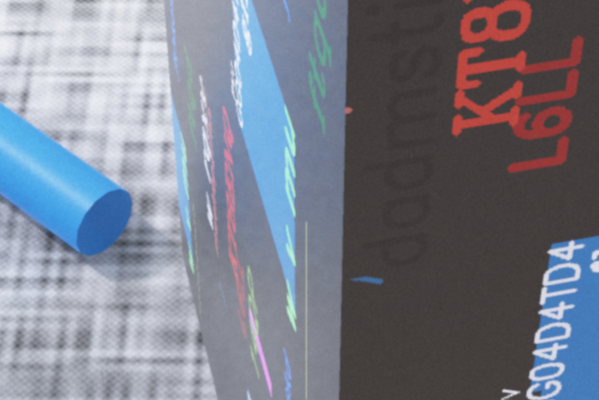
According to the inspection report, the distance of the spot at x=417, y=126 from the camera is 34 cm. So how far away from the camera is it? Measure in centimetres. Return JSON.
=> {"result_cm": 34}
